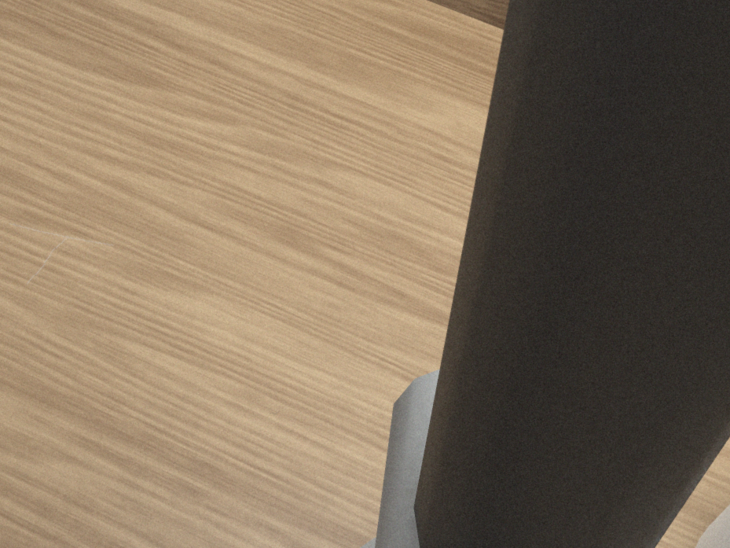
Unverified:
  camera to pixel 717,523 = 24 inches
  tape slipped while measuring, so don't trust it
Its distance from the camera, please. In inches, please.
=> 18.4
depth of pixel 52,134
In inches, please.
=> 23
